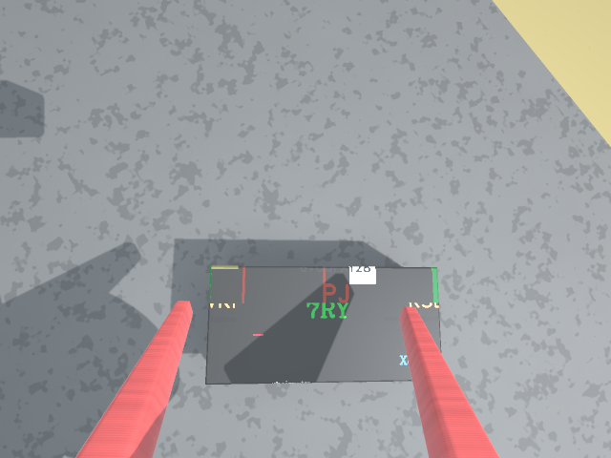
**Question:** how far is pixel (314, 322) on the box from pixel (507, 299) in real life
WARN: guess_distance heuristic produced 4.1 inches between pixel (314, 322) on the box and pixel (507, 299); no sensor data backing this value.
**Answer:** Estimated: 5.6 inches.

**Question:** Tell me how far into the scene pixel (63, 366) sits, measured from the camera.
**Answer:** The camera is 7.9 inches from pixel (63, 366).

